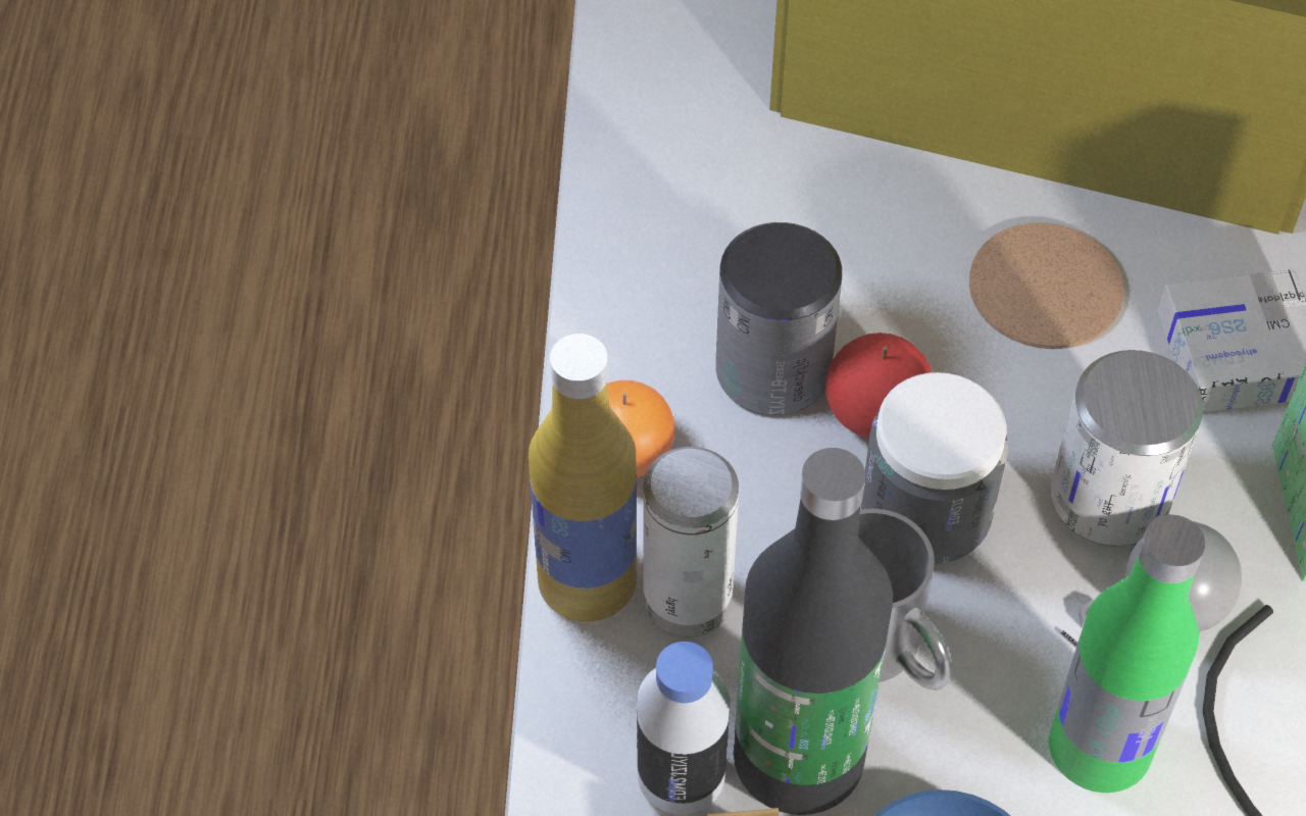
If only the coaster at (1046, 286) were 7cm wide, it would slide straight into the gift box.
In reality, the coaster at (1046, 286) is 10cm wide.
